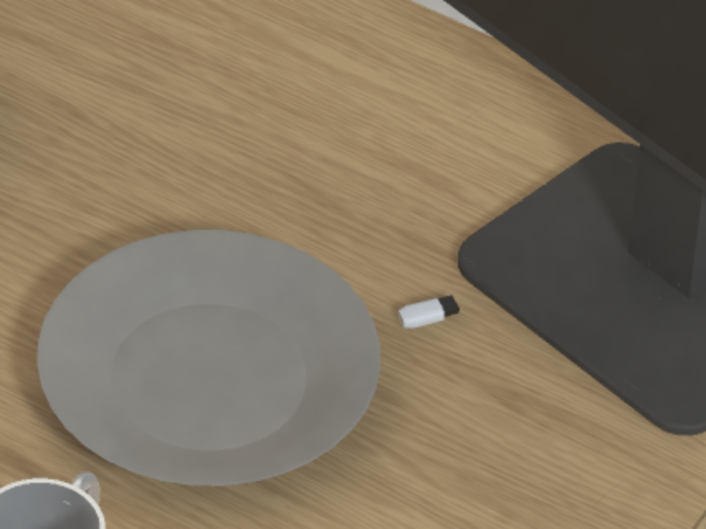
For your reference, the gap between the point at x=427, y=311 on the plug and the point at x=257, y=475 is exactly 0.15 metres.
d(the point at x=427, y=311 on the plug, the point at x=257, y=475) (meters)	0.15
